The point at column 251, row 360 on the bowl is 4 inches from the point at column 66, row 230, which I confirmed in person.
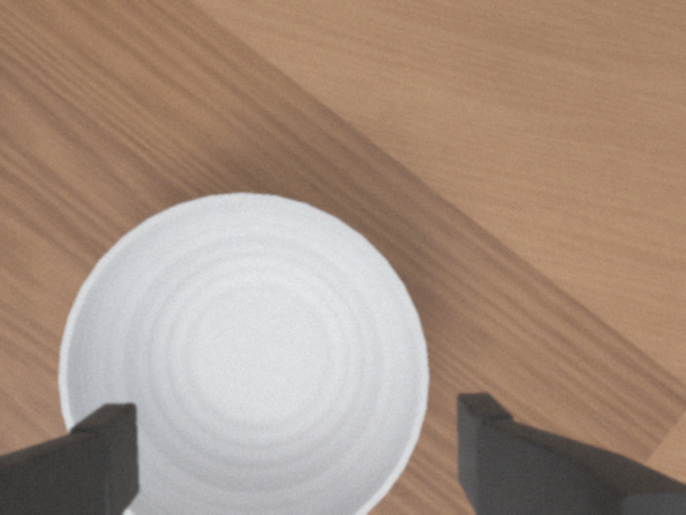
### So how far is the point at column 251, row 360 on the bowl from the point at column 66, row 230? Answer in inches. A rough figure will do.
4

